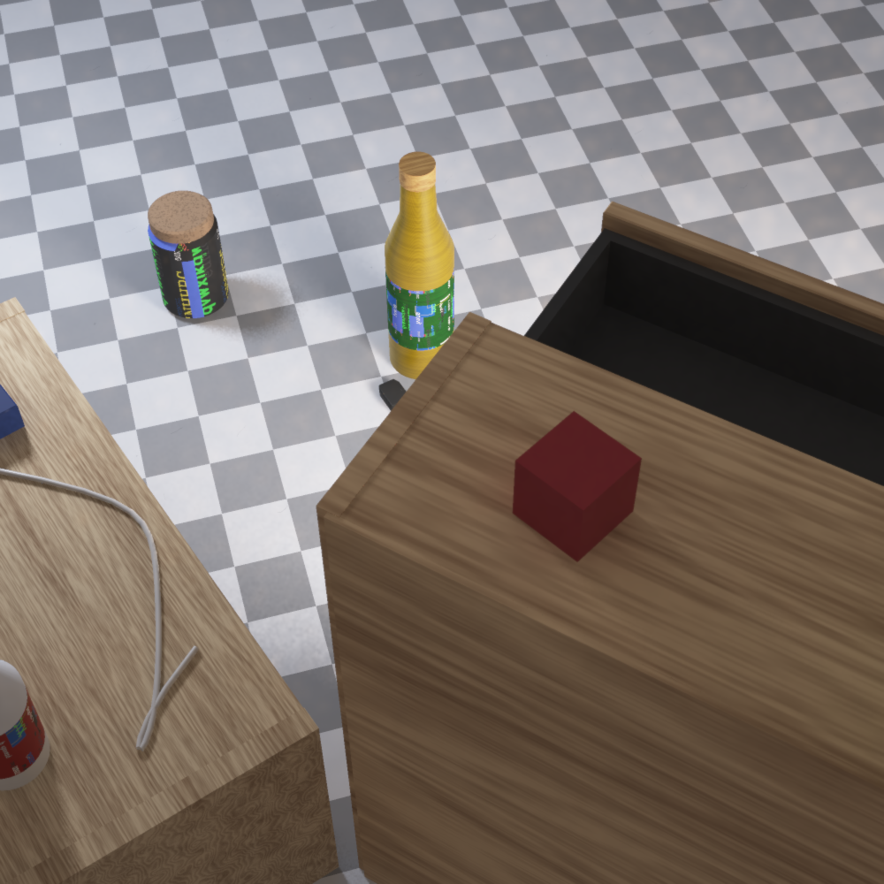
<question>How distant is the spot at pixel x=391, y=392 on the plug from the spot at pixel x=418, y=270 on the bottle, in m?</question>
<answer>0.13</answer>
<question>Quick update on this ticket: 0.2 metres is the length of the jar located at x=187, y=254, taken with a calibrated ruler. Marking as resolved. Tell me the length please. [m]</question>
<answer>0.2</answer>
